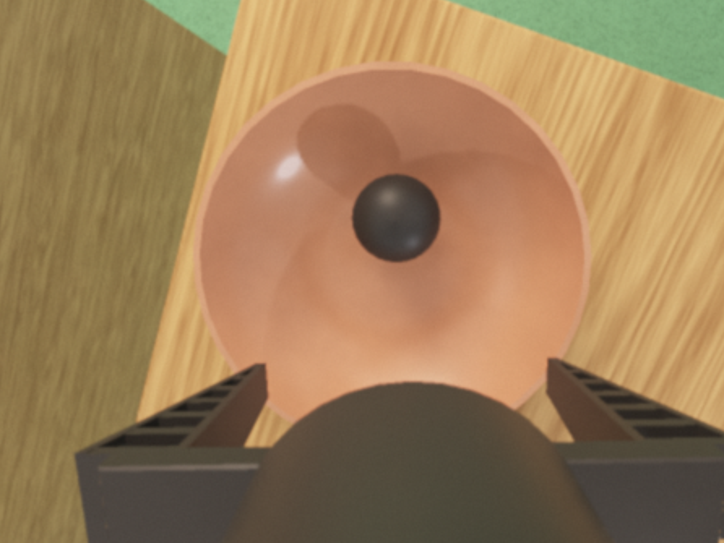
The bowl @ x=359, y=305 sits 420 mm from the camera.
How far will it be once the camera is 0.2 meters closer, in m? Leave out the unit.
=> 0.22
